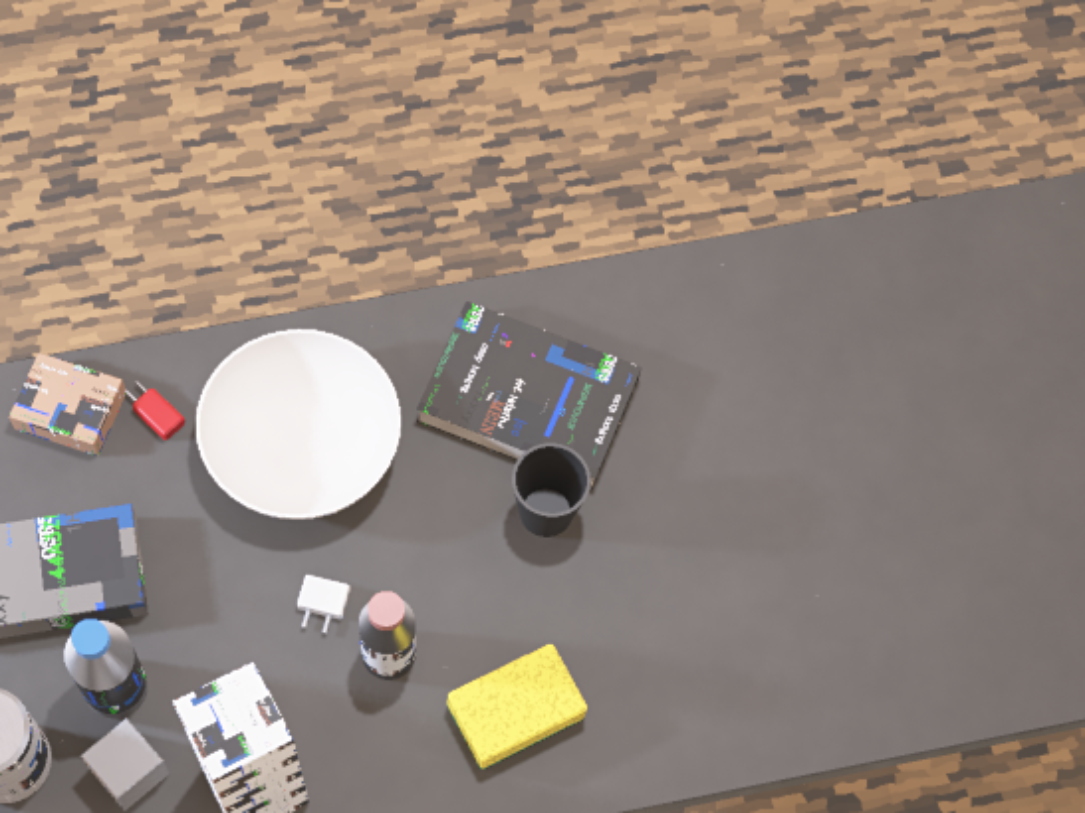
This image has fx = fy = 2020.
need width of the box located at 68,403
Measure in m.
~0.09 m
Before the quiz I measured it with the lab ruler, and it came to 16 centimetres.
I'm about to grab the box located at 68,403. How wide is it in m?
0.16 m
